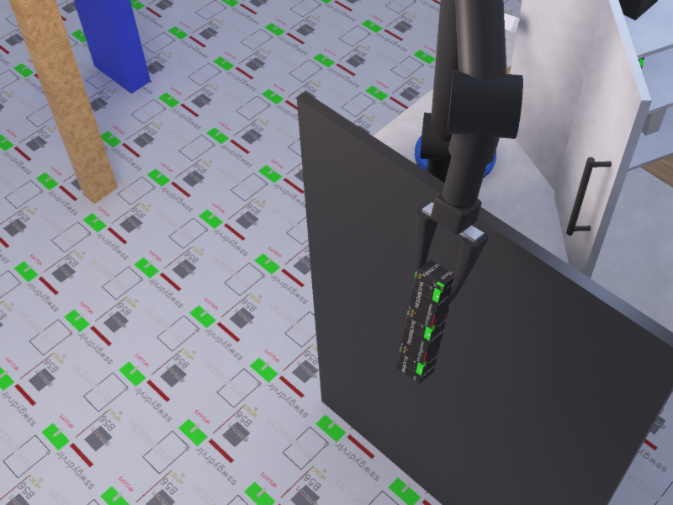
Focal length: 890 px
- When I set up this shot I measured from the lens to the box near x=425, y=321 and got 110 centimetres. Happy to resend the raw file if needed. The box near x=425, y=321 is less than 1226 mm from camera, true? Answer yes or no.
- Yes.
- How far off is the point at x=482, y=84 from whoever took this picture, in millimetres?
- That's 892 mm.
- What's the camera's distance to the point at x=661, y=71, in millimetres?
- The depth is 1362 mm.
